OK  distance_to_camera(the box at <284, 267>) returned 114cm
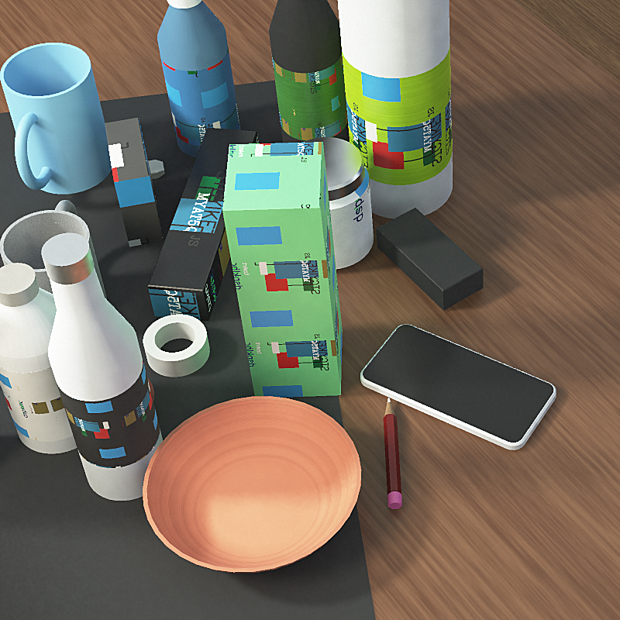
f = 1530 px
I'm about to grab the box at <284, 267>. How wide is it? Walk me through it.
Depth ≈ 114.0 cm, as given
Endpoints: (234, 274), (334, 264)
Span in the image = sqrt((334 - 234)^2 + (274 - 264)^2) = 100 px
Actual span = depth * span in the image / focal length = 114.0 * 100 / 1530 = 7.5 cm
